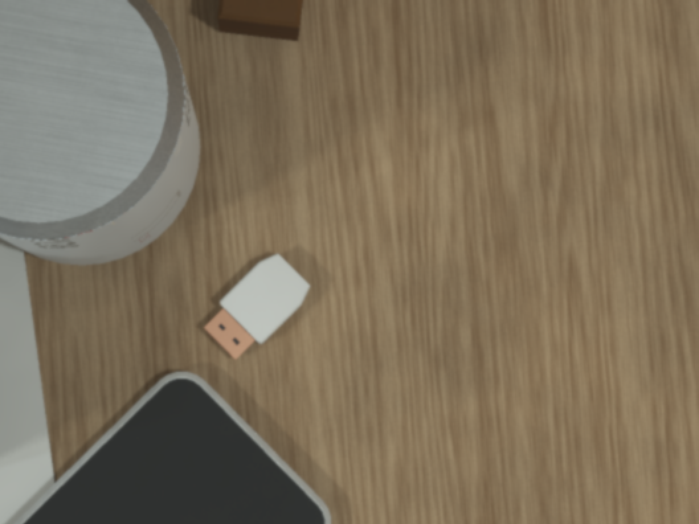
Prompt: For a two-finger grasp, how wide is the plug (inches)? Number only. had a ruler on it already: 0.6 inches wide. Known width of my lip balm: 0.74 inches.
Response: 0.6

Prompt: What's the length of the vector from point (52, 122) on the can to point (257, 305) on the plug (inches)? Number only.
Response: 3.9

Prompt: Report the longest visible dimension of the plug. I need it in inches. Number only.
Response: 1.1

